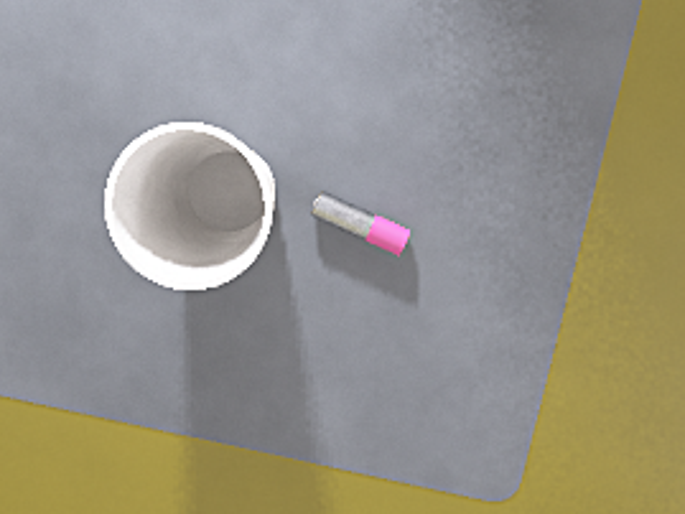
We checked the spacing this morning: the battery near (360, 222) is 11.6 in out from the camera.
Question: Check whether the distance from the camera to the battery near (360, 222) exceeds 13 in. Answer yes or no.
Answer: No.

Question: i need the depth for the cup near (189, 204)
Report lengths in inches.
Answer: 11.9 in.

